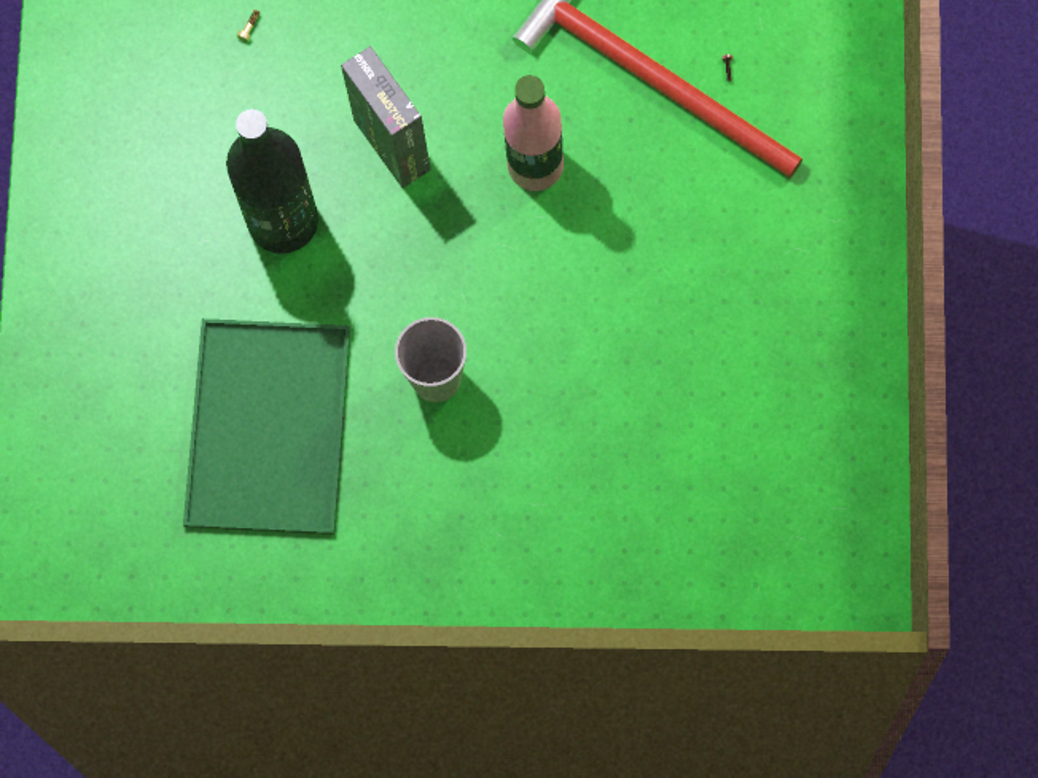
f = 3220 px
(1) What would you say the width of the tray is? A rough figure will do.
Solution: about 16 cm
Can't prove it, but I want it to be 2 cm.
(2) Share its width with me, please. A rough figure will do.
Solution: about 16 cm
